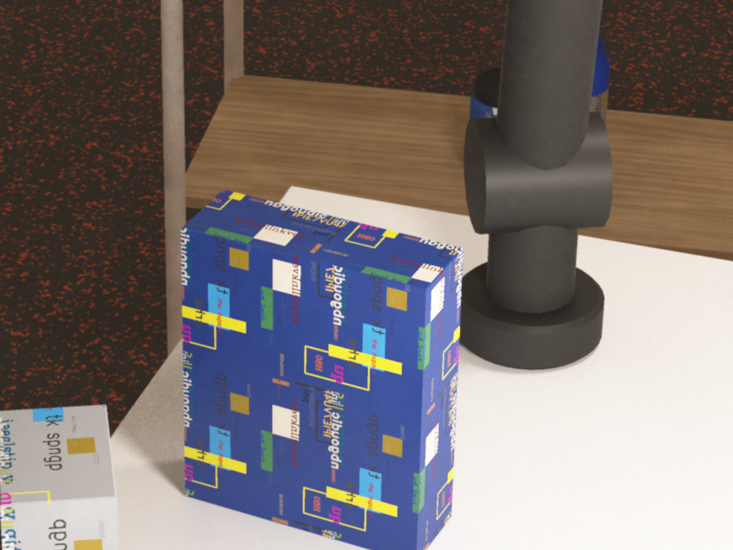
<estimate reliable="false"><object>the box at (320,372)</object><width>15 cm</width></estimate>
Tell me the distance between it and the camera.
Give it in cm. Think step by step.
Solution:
Real span ≈ 17.1 cm
Edge pixels: (183, 370), (457, 382)
Apparent span = √((457 - 183)² + (382 - 370)²) = 274 px
Focal length ≈ 2810 px
Distance from the camera = focal length · real span / apparent span = 2810 · 17.1 / 274 = 175.4 cm
